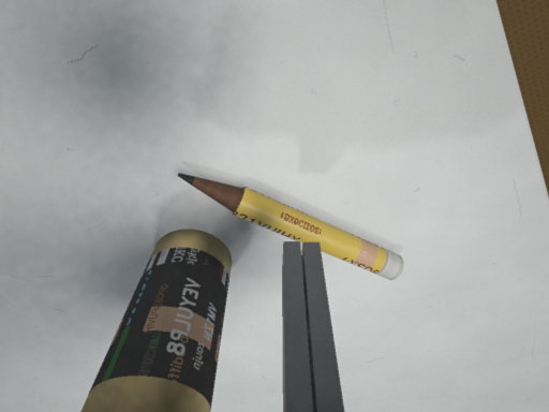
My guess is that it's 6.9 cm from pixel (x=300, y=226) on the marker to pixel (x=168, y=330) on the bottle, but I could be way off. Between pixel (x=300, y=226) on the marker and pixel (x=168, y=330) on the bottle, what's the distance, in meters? 0.074 m
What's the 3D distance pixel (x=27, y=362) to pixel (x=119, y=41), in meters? 0.256 m
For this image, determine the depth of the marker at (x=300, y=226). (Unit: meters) 0.158 m
